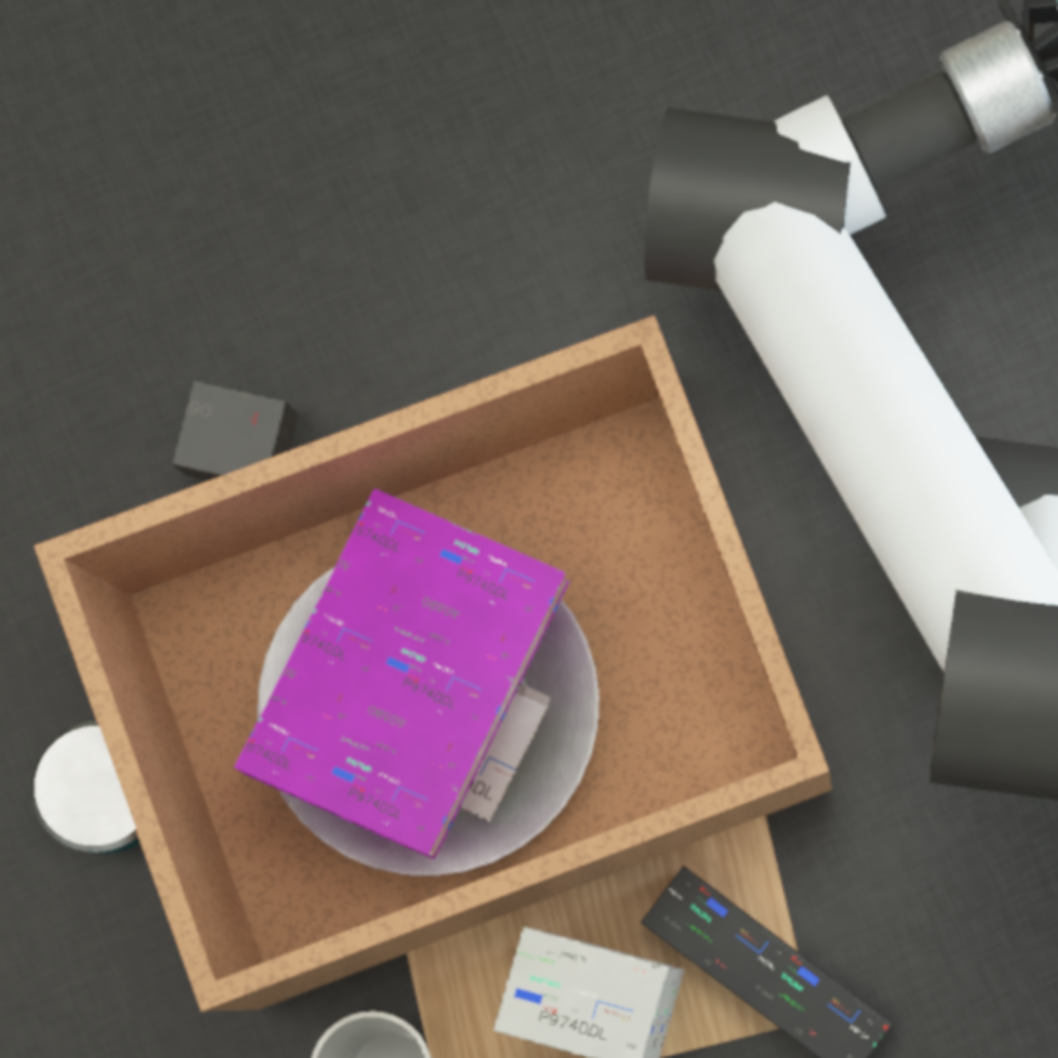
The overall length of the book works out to 0.19 metres.
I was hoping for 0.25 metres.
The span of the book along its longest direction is 0.19 metres.
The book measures 0.14 metres across.
